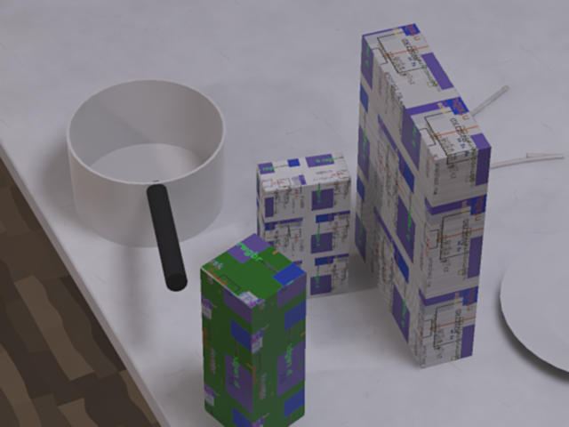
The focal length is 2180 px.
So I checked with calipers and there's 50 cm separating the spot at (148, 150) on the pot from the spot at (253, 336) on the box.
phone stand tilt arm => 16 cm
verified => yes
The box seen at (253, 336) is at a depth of 212 cm.
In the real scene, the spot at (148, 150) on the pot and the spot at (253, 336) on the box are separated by 50 cm, point to point.
